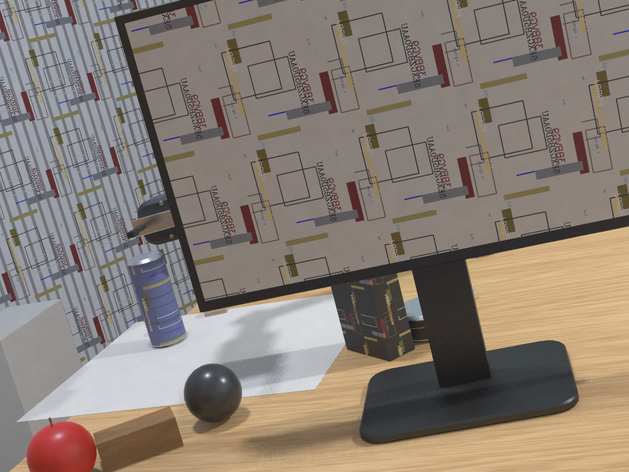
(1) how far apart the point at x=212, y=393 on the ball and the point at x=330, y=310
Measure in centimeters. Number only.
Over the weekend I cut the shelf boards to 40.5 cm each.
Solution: 36.1
